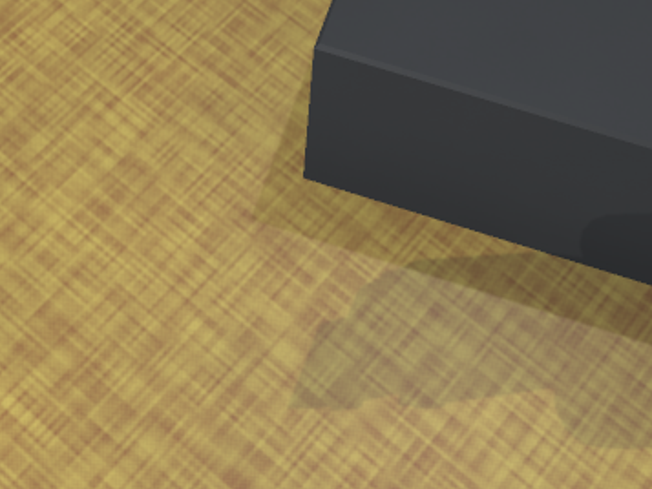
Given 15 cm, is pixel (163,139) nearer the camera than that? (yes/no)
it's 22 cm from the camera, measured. no
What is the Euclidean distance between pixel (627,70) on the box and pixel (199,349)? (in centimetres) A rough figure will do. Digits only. 11
